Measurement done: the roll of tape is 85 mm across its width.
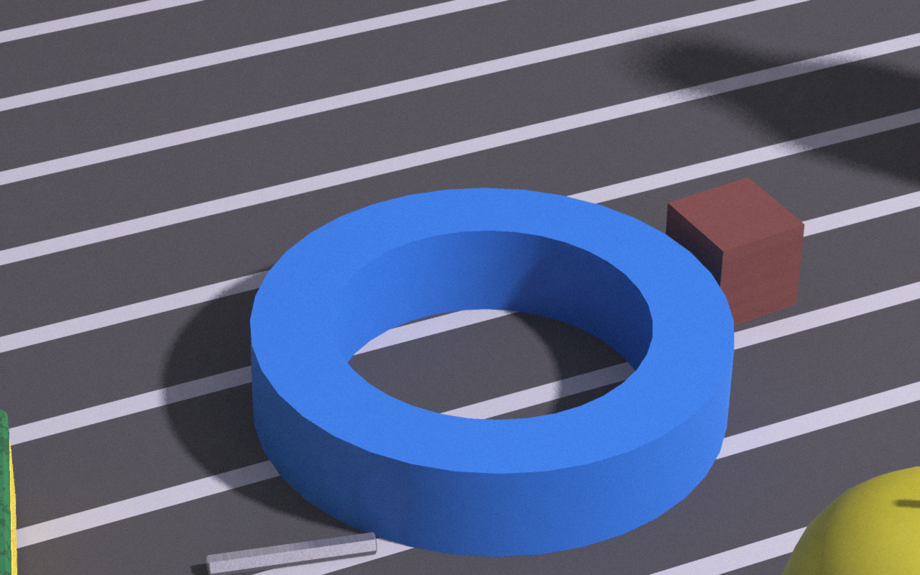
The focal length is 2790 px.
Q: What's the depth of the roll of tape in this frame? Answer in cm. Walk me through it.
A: Actual span ≈ 8.5 cm (given)
Edges: (251, 360), (730, 384)
Span in the image = √((730 − 251)² + (384 − 360)²) = 480 px
Distance from the camera = focal length × actual span ÷ span in the image = 2790 × 8.5 ÷ 480 = 49.4 cm
